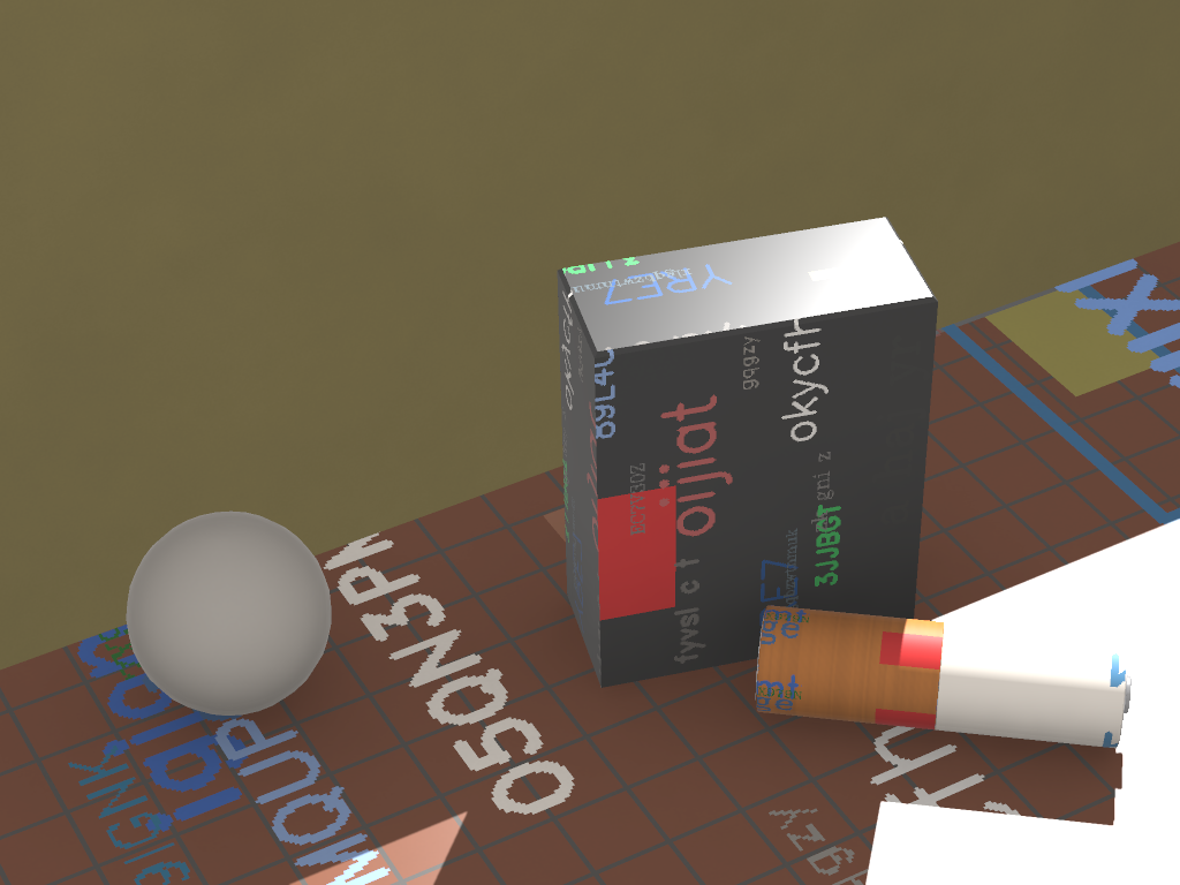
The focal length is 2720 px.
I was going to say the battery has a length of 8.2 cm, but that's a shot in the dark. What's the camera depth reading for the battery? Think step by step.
Real size ~ 7.0 cm
Opposite edges: (759, 657), (1129, 694)
Size in pixels = sqrt((1129 - 759)**2 + (694 - 657)**2) = 372 px
Distance = focal length * real size / size in pixels = 2720 * 7.0 / 372 = 51.2 cm
